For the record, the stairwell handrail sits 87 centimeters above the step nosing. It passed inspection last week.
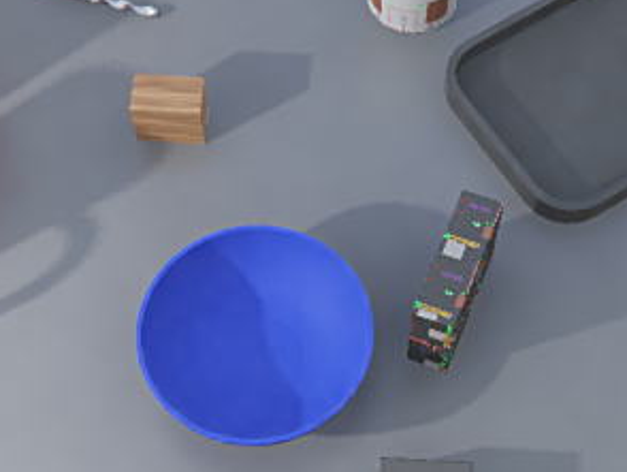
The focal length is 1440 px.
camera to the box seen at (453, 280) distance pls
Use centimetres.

87.7cm

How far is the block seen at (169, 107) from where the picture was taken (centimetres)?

97.4cm

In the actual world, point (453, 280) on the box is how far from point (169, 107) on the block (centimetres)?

23.5cm

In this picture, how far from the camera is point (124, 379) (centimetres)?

93.1cm

